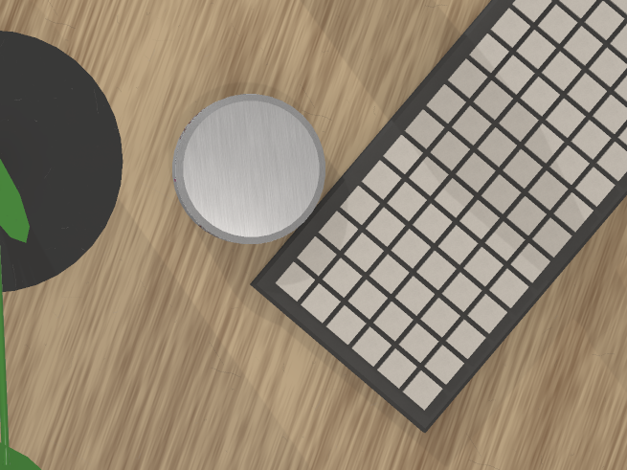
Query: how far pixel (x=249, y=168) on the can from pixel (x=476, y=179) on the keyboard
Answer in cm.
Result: 13 cm
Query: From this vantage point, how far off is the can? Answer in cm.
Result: 189 cm
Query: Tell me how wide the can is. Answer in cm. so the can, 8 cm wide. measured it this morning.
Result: 8 cm
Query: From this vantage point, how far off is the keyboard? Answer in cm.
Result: 178 cm
